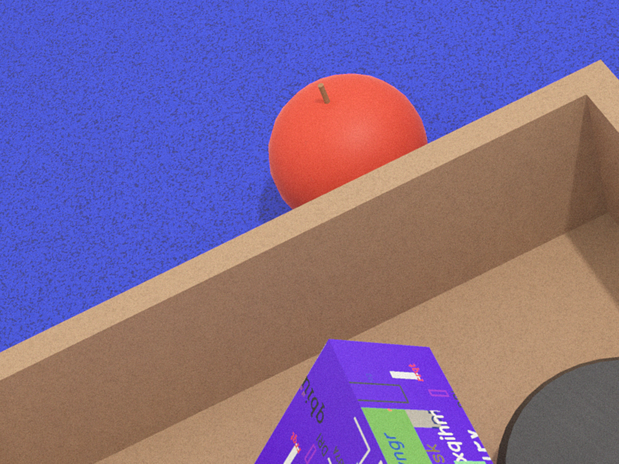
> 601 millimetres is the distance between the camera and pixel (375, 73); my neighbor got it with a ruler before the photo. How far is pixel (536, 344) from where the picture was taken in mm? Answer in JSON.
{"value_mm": 471}
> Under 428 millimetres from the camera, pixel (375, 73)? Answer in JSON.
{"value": false}
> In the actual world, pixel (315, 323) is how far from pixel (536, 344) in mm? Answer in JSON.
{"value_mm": 88}
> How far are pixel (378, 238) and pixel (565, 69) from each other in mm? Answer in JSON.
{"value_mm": 156}
